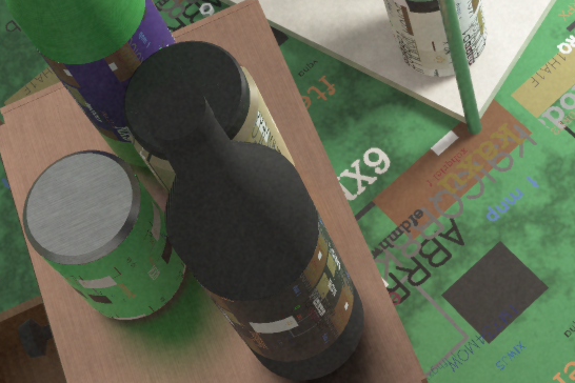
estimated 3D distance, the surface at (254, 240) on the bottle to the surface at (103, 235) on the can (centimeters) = 15.5
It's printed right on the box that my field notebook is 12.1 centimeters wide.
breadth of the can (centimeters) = 7.2
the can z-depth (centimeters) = 82.2
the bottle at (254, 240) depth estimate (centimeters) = 70
